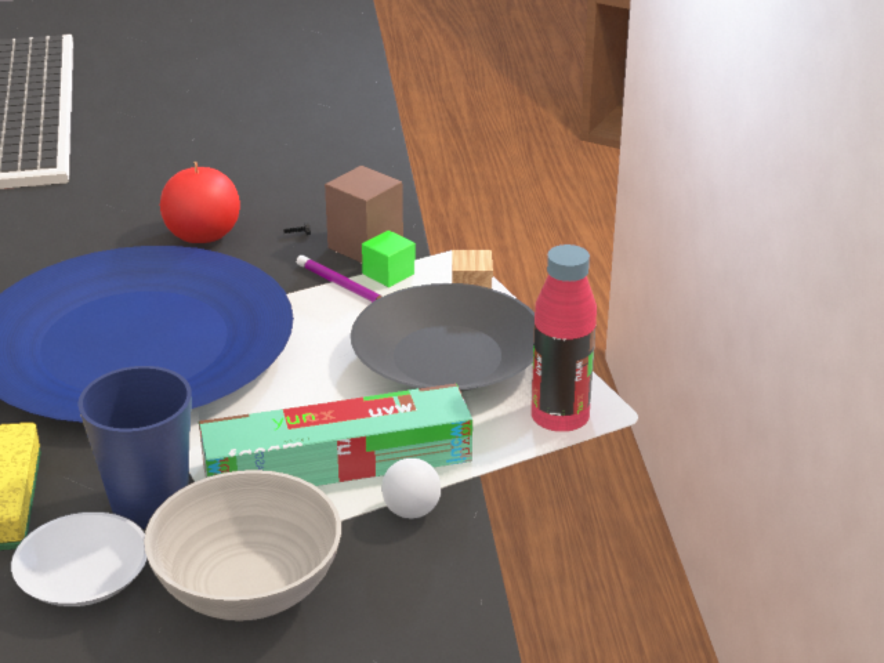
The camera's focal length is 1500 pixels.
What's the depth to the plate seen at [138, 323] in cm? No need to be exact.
about 126 cm

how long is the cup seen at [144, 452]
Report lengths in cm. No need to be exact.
about 10 cm

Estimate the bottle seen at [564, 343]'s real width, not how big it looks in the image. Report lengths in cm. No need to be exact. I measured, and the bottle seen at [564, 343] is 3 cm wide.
3 cm

